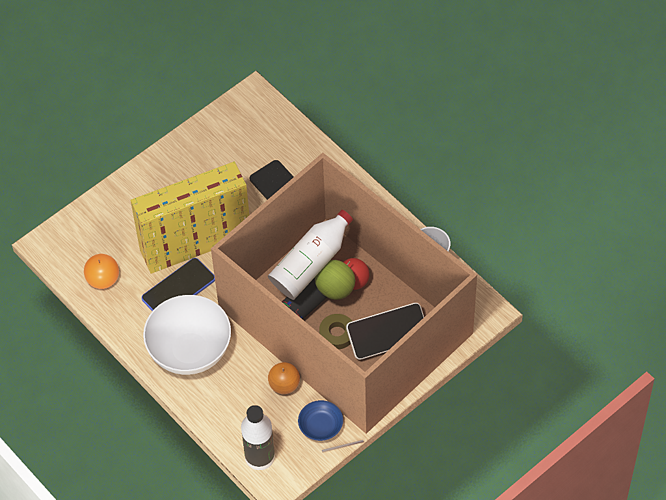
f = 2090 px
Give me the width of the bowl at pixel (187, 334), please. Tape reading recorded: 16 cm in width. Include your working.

Actual size = 16.0 cm (given)
So the width is 16.0 cm.
